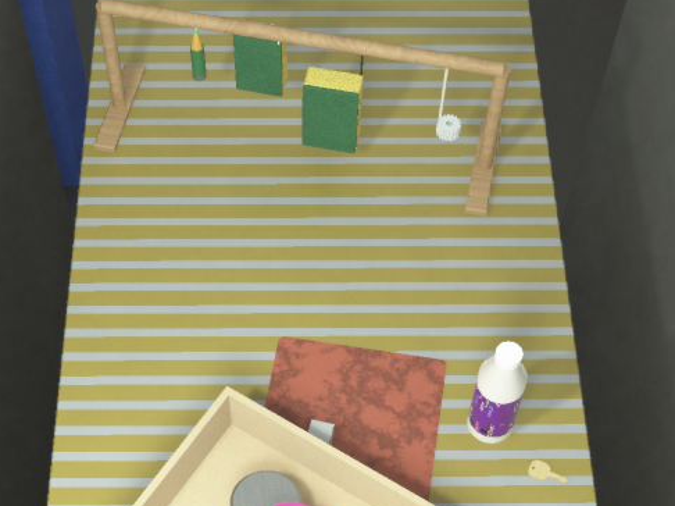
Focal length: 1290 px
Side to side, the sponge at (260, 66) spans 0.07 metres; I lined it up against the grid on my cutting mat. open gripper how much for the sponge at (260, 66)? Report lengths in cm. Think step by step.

True size: about 7.0 cm (given)
No estimate is needed, so the answer is 7.0 cm.
